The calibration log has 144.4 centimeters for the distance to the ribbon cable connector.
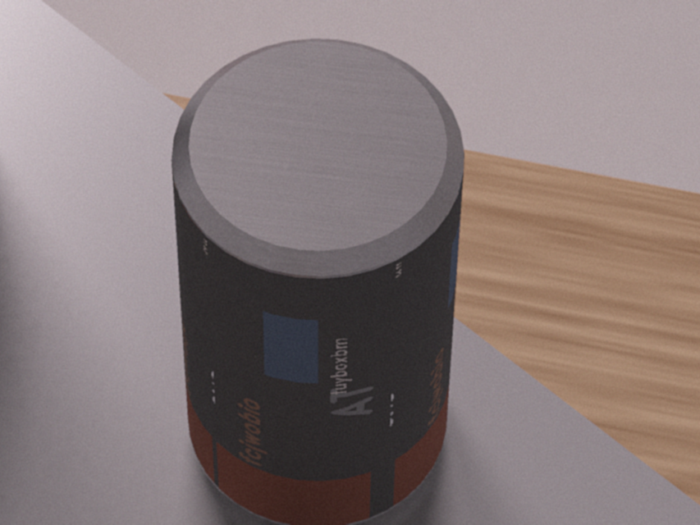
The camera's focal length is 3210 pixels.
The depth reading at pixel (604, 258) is 119.1 centimeters.
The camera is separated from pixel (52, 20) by 89.3 centimeters.
